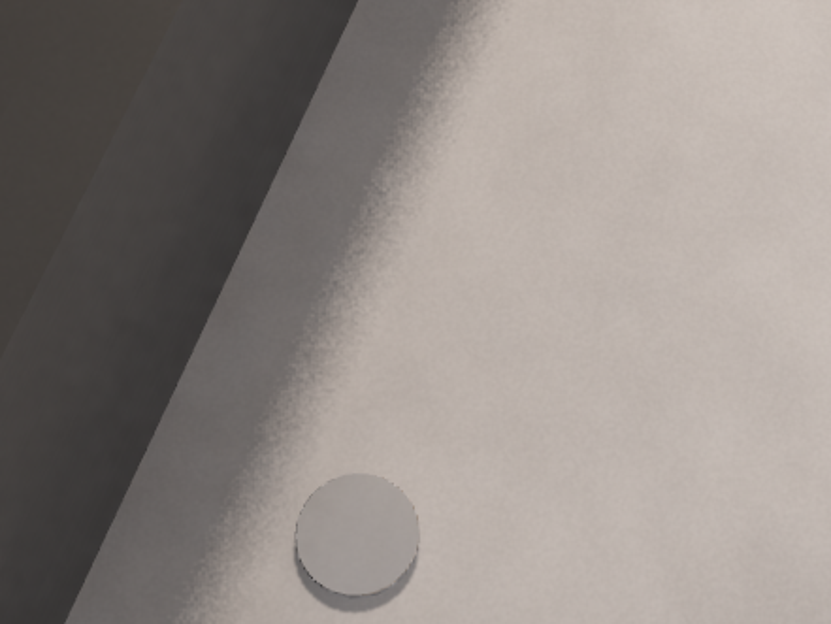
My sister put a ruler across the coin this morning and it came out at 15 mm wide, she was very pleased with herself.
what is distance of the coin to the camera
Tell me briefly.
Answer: The camera is 257 mm from the coin.
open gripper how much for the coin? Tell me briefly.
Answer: 15 mm wide.
